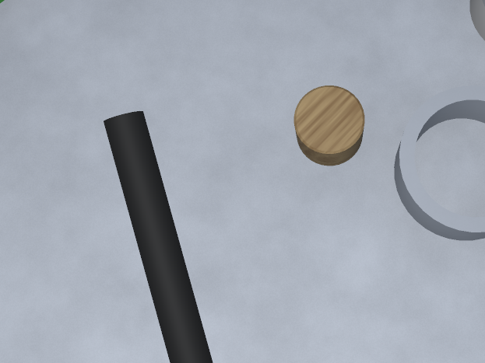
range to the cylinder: 543 mm
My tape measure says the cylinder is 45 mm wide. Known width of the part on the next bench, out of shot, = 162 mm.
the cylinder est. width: 45 mm
